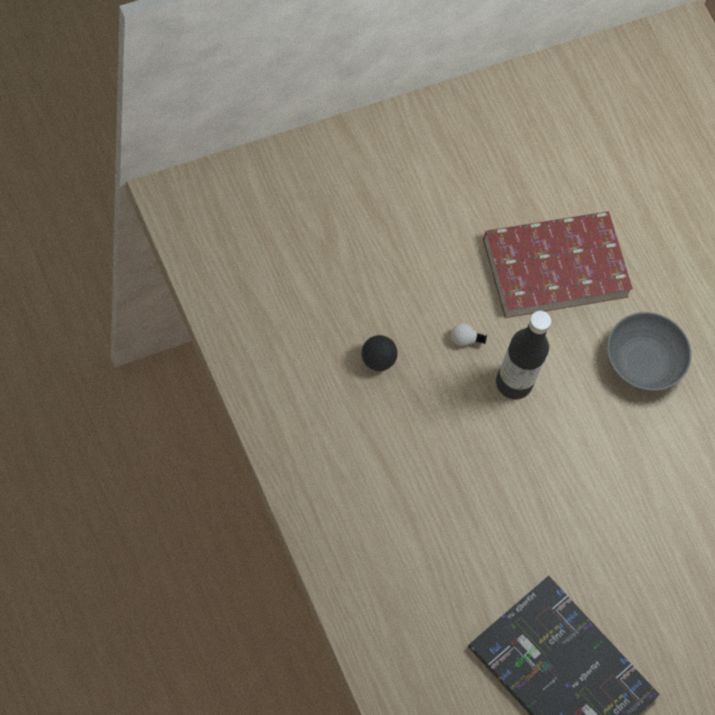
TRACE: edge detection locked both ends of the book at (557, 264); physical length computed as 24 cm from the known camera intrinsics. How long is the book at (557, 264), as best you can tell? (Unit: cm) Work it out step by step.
Actual size = 24.0 cm, as given
So the length is 24.0 cm.
